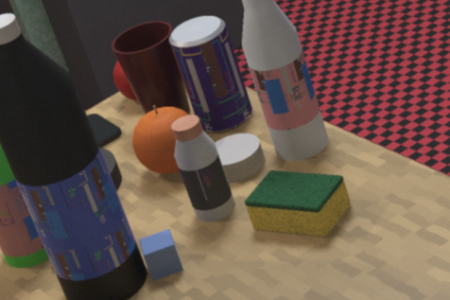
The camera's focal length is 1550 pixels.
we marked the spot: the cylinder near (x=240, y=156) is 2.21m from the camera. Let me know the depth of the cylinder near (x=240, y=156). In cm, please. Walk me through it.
Distance = 221.0 cm (as stated)
So the depth is 221.0 cm.
